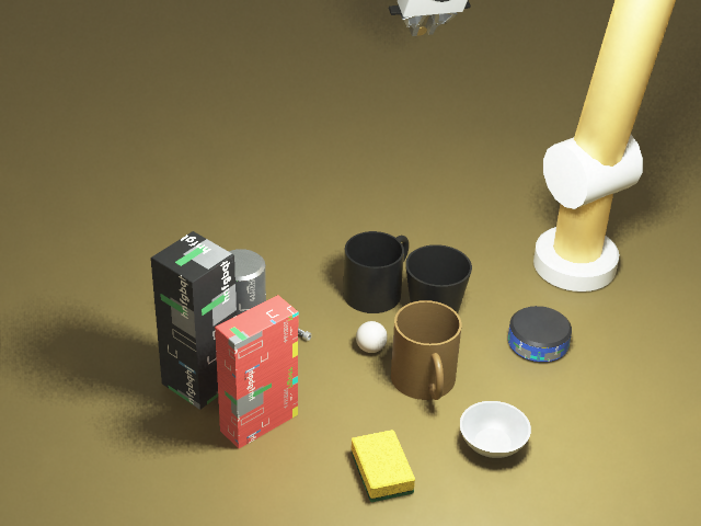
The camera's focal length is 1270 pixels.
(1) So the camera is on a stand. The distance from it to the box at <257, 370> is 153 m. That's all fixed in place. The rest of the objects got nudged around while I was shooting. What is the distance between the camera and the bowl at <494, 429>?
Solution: 162 centimeters or so.
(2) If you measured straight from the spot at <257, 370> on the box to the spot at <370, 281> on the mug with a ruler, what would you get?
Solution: Approximately 29 centimeters.
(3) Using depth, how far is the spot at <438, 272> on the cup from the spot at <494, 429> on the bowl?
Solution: That's roughly 27 centimeters.
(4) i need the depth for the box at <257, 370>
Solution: I think there's been a mix-up: it looks like 153 centimeters, not 153 m.
